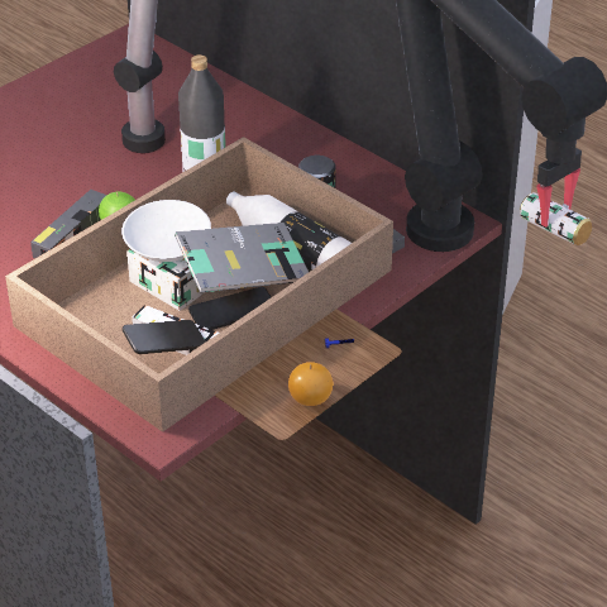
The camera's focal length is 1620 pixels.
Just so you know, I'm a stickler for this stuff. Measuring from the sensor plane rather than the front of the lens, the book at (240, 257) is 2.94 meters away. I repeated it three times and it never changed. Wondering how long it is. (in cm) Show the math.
Distance ≈ 294.0 cm (as stated)
Endpoints: (186, 262), (297, 250)
Size in pixels = √((297 - 186)² + (262 - 250)²) = 112 px
True size = distance · size in pixels / focal length = 294.0 · 112 / 1620 = 20.3 cm
